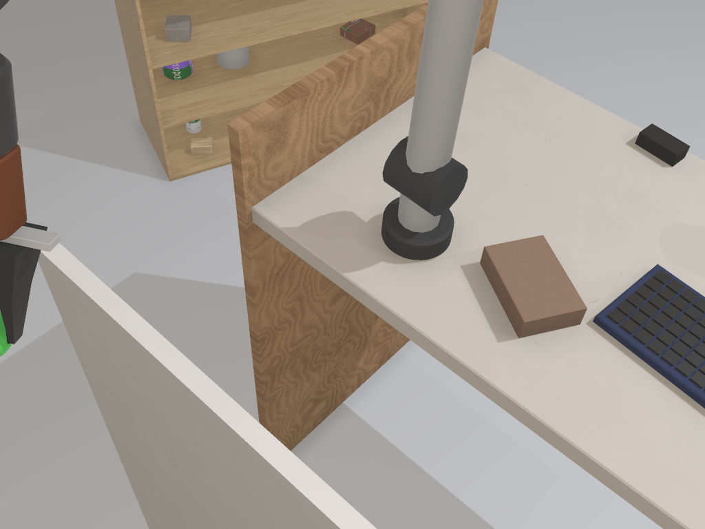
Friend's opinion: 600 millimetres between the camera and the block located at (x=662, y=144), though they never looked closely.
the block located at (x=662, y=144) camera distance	1117 millimetres.
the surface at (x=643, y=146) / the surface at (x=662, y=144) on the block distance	31 millimetres.
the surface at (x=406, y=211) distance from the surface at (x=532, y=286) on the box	176 millimetres.
